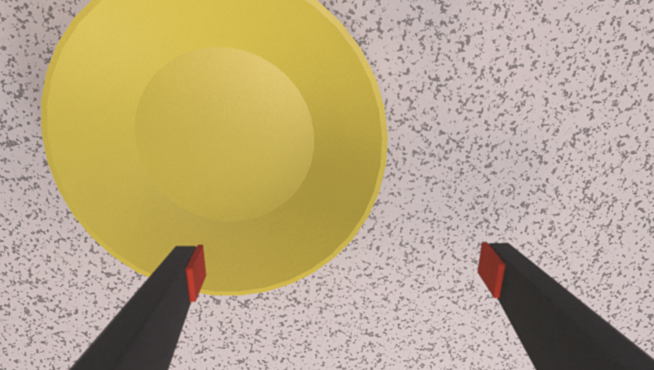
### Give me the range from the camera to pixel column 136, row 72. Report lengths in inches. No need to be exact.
Seen from the camera, pixel column 136, row 72 lies at a depth of 9 in.

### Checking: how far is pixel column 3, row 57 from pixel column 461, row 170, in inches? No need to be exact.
The straight-line distance between pixel column 3, row 57 and pixel column 461, row 170 is 10 in.

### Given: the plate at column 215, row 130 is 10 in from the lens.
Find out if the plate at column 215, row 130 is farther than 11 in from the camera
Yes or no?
no

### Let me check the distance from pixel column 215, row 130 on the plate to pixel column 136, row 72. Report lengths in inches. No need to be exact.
The vector from pixel column 215, row 130 on the plate to pixel column 136, row 72 has a length of 2 in.

